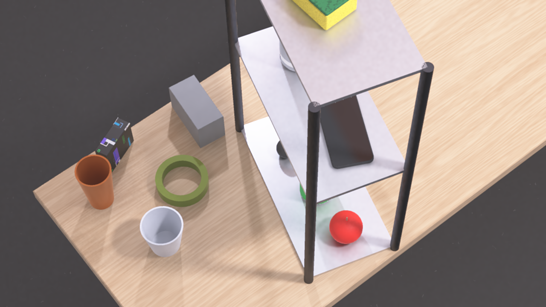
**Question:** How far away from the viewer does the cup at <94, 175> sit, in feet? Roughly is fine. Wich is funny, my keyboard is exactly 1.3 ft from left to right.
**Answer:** 7 ft

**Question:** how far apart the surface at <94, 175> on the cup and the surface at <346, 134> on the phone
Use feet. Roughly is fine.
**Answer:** 2 ft

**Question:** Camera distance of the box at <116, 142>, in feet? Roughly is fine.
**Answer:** 7 ft

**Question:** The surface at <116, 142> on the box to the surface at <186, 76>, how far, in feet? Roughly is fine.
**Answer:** 3 ft

